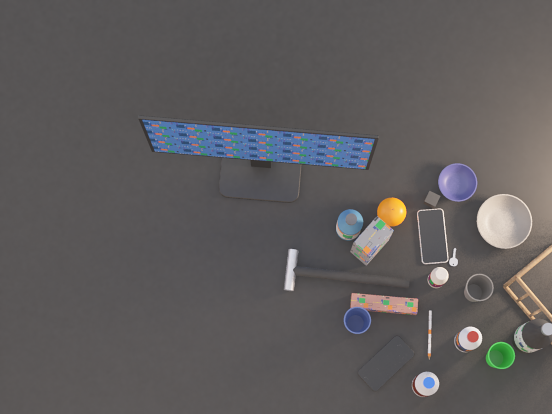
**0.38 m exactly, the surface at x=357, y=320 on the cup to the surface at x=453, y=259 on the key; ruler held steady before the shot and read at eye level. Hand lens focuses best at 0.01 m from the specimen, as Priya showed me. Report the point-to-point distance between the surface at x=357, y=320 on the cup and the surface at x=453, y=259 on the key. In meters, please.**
I get 0.38 m.

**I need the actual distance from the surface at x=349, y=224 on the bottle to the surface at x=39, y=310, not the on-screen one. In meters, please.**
It comes to 1.06 m.

